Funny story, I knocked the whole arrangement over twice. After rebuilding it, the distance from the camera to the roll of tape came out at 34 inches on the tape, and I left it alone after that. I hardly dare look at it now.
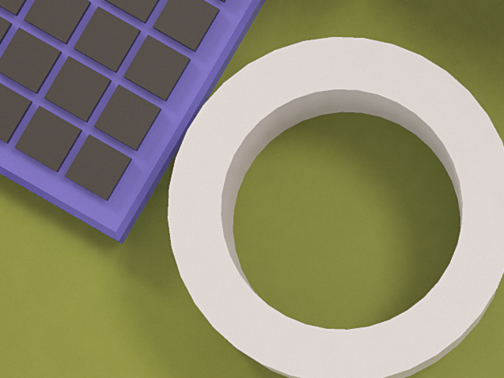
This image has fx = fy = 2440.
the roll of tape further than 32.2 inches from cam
yes
